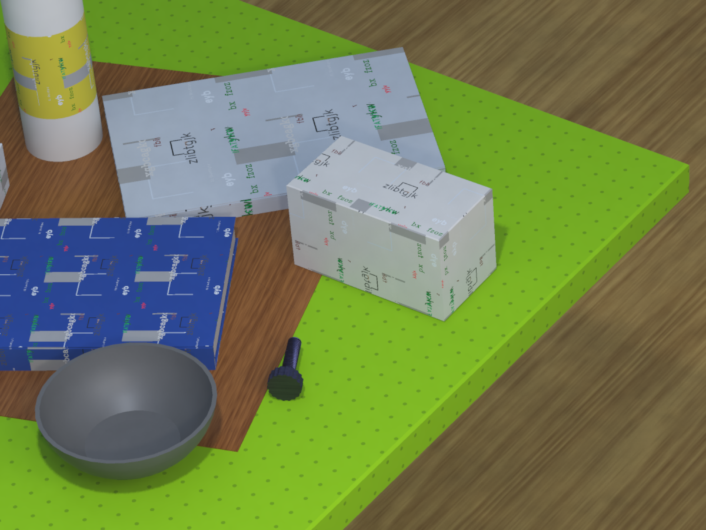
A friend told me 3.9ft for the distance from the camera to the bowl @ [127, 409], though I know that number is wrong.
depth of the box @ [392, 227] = 6.6ft
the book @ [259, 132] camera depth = 7.3ft
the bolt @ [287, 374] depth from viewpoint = 6.5ft
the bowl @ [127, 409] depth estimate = 6.5ft
